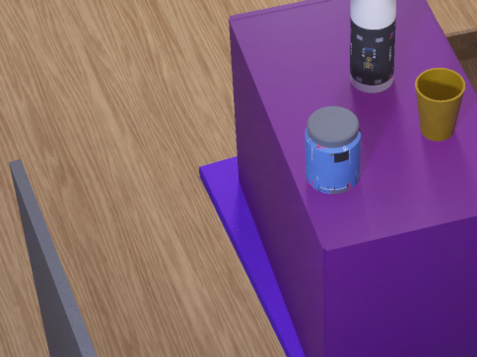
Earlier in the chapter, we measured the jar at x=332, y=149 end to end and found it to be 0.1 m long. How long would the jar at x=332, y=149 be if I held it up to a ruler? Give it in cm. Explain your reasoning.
True size ≈ 10.0 cm (from the question)
Answer: 10.0 cm
